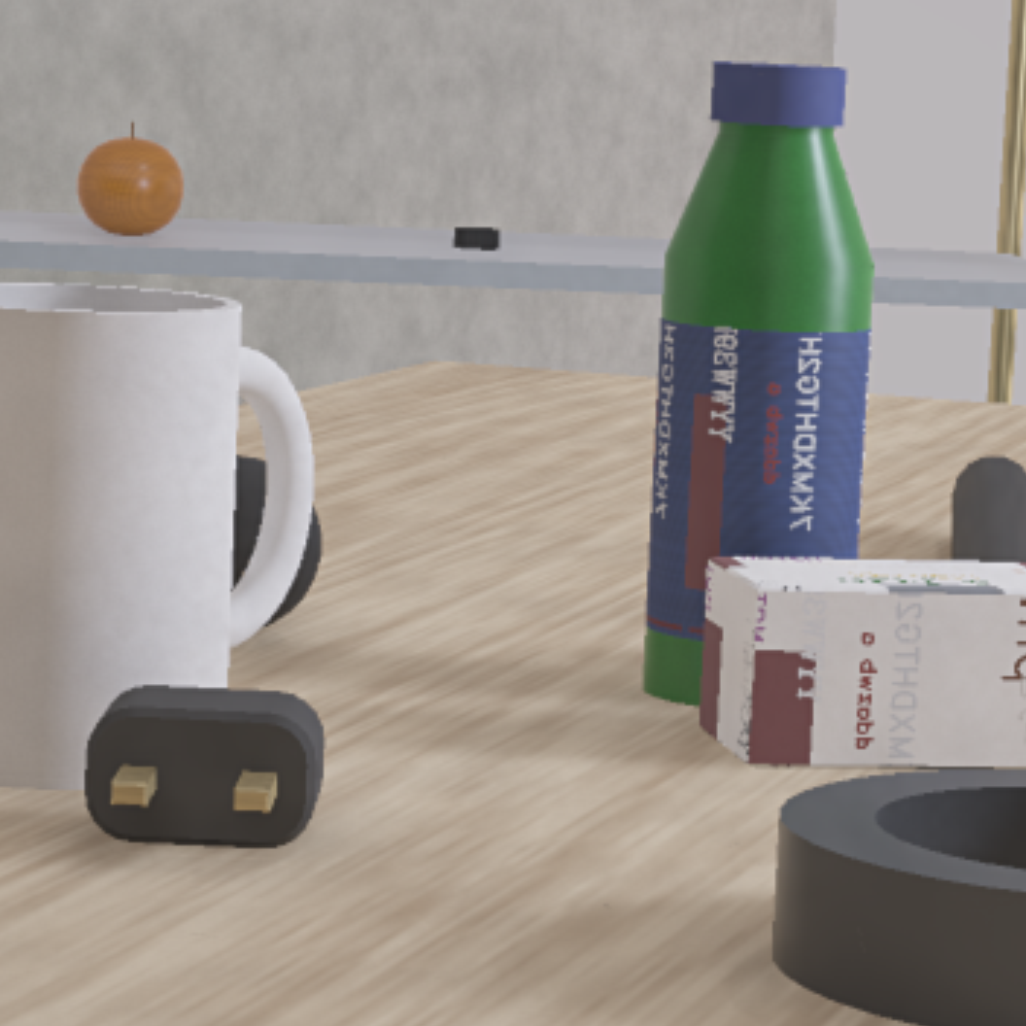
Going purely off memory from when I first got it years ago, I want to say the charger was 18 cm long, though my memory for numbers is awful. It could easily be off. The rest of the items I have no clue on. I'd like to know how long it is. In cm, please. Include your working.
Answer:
Distance ≈ 76.3 cm
Edge pixels: (85, 761), (321, 772)
Span in the image = √((321 - 85)² + (772 - 761)²) = 236 px
Focal length ≈ 4190 px
True span = distance · span in the image / focal length = 76.3 · 236 / 4190 = 4.3 cm
